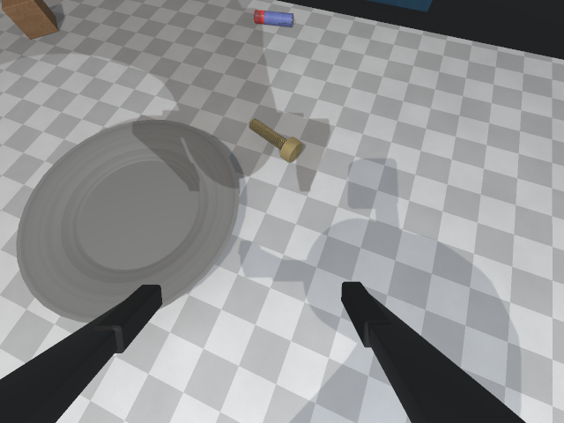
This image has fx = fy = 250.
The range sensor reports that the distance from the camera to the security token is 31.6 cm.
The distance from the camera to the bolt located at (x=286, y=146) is 23 cm.
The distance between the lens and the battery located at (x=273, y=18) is 32 cm.
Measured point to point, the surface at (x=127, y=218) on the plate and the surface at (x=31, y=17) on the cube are 32.1 cm apart.
